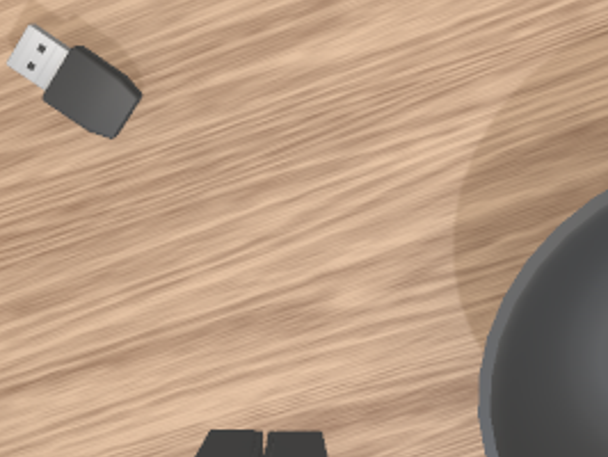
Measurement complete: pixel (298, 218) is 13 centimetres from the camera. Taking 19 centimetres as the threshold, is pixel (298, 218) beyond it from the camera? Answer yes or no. No
